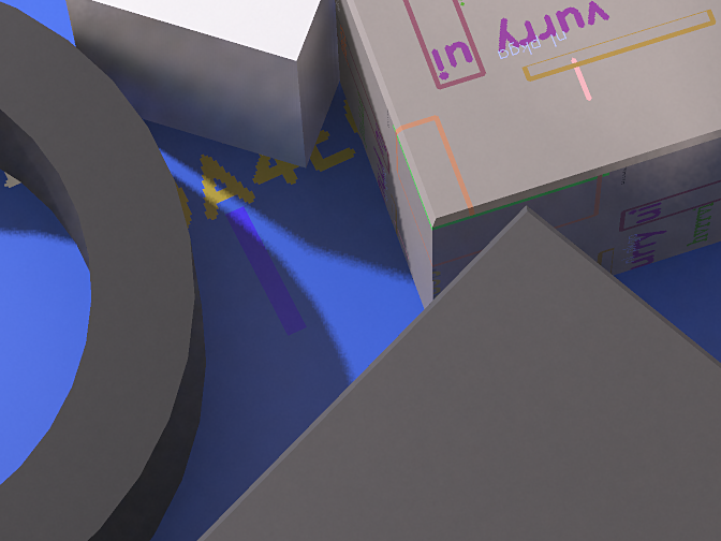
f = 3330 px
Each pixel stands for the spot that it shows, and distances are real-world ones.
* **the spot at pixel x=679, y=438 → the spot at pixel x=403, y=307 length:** 107 mm
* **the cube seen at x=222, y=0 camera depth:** 464 mm
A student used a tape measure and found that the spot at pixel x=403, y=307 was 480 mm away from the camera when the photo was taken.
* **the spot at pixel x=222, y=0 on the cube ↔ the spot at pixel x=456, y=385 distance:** 100 mm
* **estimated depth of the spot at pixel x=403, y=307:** 480 mm
